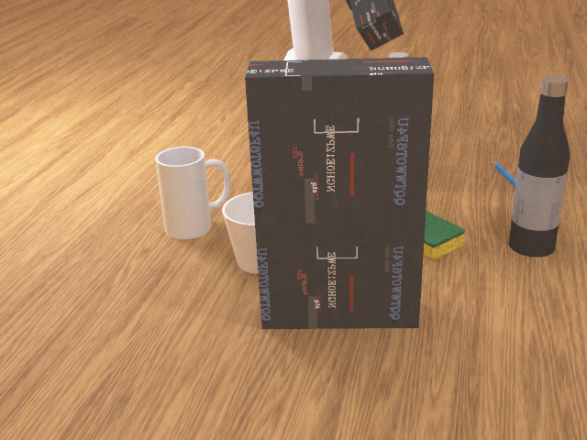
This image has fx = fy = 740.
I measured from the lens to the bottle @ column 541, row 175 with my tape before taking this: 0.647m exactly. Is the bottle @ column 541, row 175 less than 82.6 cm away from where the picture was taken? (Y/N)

Y.

